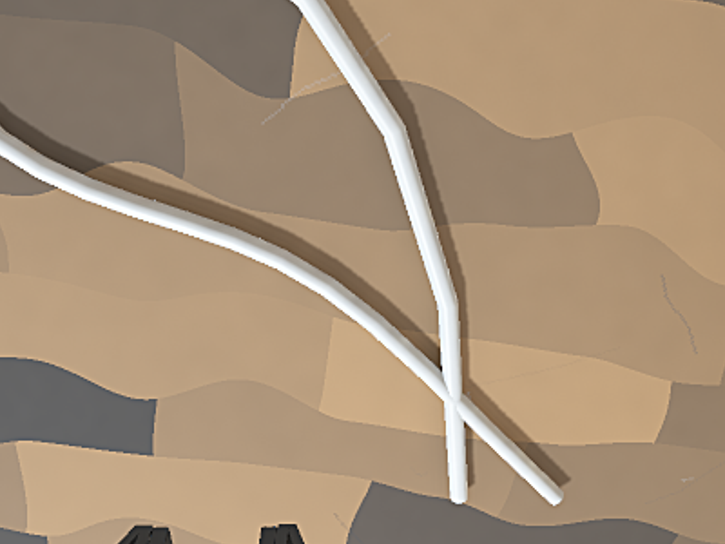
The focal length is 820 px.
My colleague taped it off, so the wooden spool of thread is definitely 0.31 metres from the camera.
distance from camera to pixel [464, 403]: 0.227 metres.
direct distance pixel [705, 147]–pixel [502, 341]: 0.07 metres.
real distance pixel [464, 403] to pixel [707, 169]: 0.087 metres.
